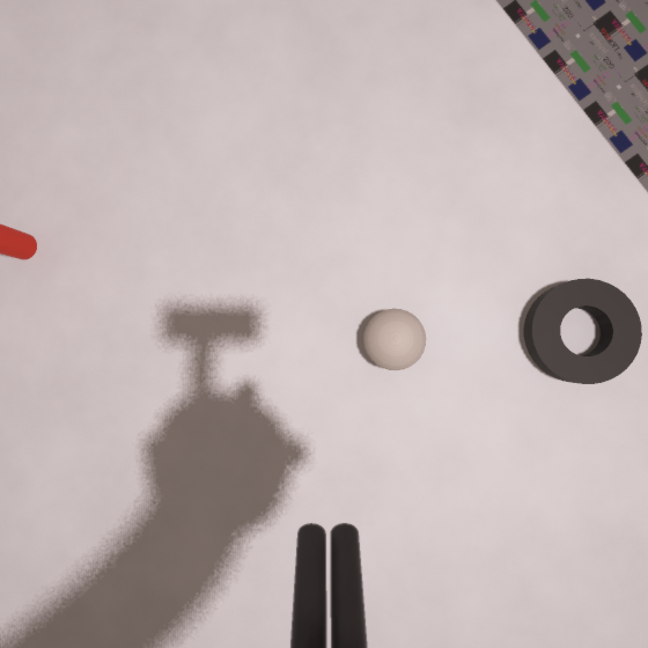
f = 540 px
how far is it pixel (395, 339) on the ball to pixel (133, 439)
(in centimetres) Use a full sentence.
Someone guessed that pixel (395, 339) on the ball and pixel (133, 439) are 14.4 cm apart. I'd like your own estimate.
In the real scene, pixel (395, 339) on the ball and pixel (133, 439) are separated by 19.7 cm, point to point.

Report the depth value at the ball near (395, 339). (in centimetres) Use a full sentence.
The range from the camera to the ball near (395, 339) is 32.9 cm.

